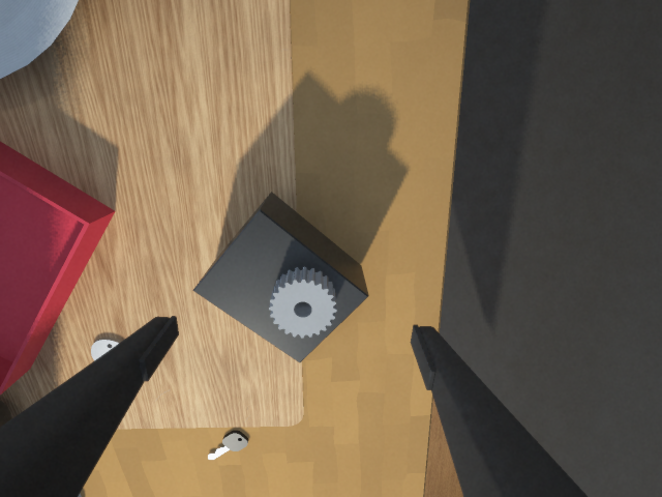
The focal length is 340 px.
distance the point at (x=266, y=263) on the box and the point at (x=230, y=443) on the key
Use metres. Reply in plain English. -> Straight-line distance, the point at (x=266, y=263) on the box to the point at (x=230, y=443) on the key: 0.205 meters.
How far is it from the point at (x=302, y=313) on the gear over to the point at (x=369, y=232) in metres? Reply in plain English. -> The straight-line distance between the point at (x=302, y=313) on the gear and the point at (x=369, y=232) is 0.078 meters.
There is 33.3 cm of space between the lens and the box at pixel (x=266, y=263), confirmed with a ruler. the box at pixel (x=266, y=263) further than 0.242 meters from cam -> Yes.
